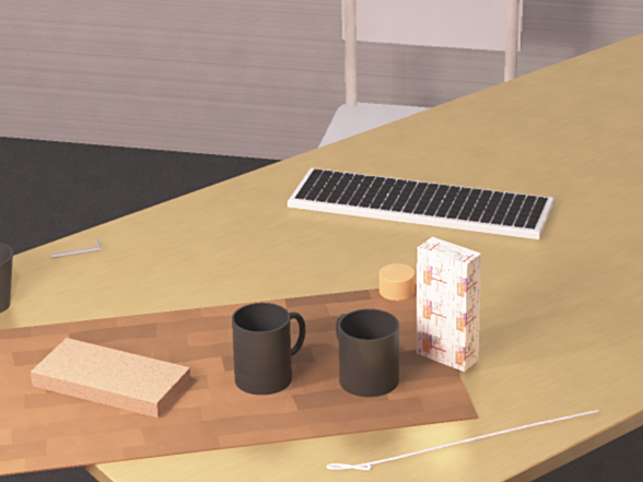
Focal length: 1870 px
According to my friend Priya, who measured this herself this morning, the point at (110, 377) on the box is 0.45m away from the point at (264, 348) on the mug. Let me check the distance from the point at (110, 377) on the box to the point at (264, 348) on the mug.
0.45m
